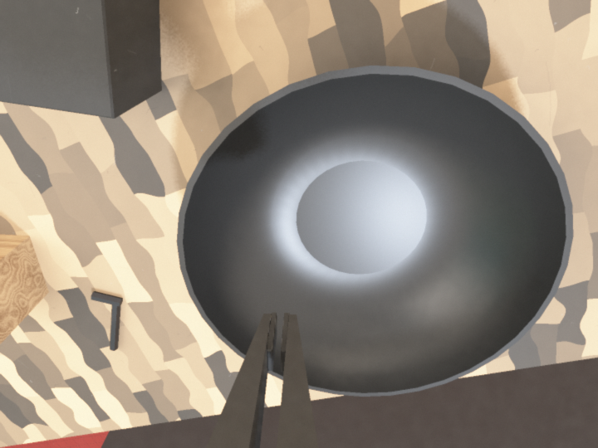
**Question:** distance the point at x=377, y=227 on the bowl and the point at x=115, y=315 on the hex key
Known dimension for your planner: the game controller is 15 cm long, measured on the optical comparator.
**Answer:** 19 cm

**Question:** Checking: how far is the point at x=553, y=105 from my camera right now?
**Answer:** 21 cm

